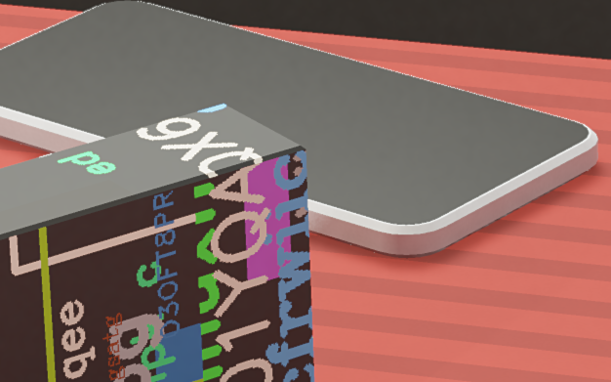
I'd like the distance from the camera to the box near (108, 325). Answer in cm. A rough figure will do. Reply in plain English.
The scene depth at the box near (108, 325) is 95 cm.
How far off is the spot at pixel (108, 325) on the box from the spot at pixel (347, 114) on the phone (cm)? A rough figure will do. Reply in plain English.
Going straight from the spot at pixel (347, 114) on the phone to the spot at pixel (108, 325) on the box covers 20 cm.
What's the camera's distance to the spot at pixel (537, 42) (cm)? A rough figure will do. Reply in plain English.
Seen from the camera, the spot at pixel (537, 42) lies at a depth of 157 cm.
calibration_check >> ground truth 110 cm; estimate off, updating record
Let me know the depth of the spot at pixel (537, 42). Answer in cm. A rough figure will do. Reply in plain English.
The range from the camera to the spot at pixel (537, 42) is 110 cm.
